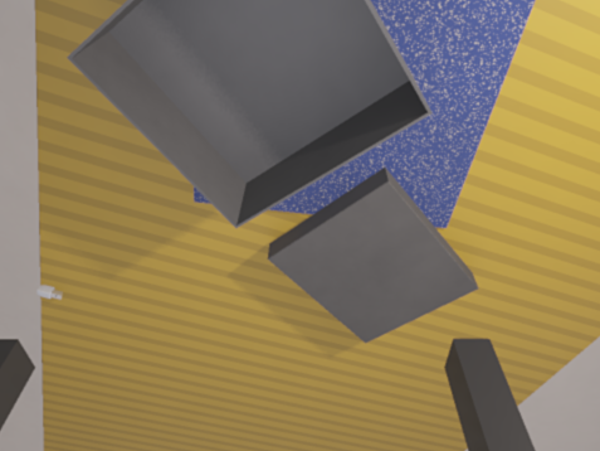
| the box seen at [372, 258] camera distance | 50 cm. |
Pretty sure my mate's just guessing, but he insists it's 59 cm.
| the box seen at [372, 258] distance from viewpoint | 50 cm. |
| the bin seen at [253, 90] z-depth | 42 cm. |
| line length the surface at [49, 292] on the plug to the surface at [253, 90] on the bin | 39 cm. |
